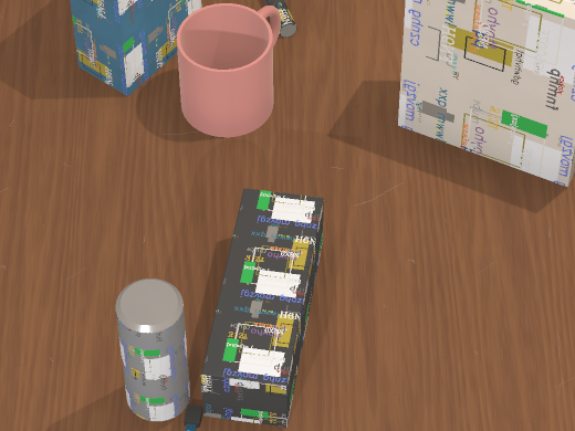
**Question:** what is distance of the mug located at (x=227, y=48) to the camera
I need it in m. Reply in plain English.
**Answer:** The range from the camera to the mug located at (x=227, y=48) is 1.82 meters.

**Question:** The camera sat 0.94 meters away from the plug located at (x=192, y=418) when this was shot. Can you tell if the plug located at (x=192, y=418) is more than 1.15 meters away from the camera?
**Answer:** No.

